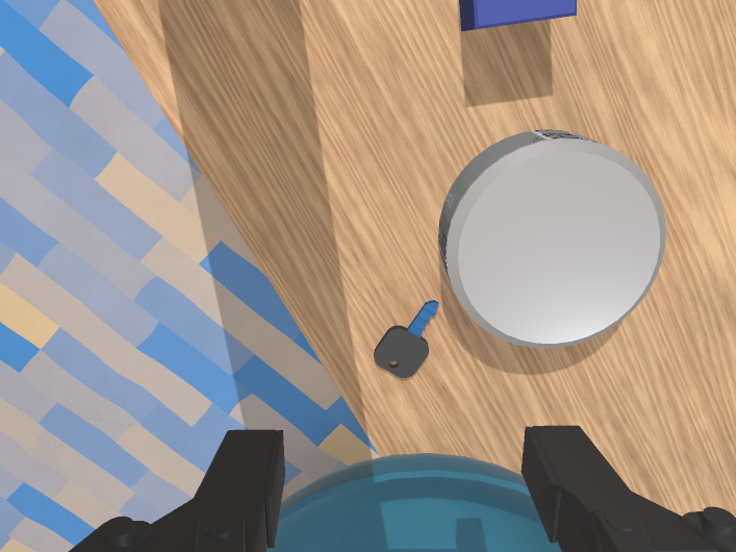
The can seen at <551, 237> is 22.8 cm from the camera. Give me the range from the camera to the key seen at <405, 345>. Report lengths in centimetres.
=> 27.4 centimetres
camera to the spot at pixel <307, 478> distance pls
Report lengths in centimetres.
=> 30.2 centimetres
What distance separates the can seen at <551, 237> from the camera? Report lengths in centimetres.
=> 22.8 centimetres
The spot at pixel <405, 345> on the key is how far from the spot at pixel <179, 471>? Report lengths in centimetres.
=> 12.3 centimetres
